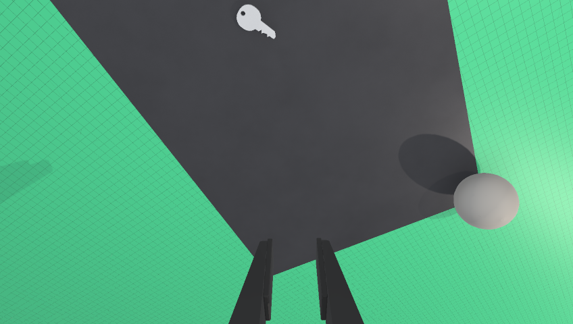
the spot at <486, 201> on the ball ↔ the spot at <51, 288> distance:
58.1 centimeters
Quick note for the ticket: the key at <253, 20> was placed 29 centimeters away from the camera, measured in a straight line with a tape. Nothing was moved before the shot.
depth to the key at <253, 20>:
29 centimeters
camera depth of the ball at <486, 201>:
35.7 centimeters
